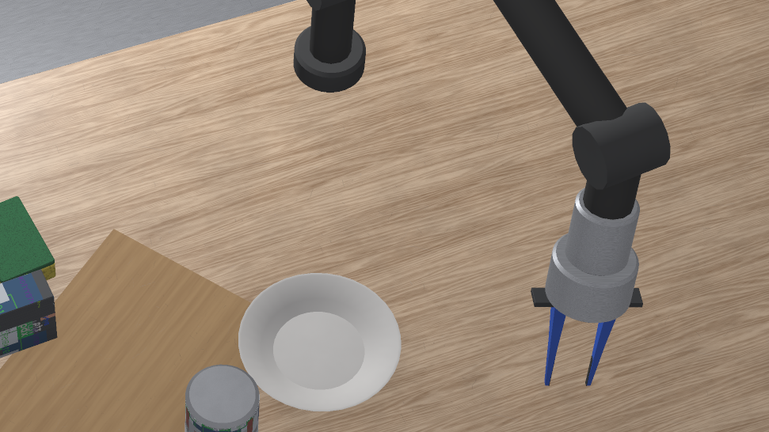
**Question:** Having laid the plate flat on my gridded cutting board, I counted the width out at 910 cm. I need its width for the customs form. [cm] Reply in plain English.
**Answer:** Roughly 17 cm. The 910 cm figure must have the wrong number or unit.

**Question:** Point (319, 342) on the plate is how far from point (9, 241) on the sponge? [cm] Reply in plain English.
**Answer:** The distance is about 35 cm.

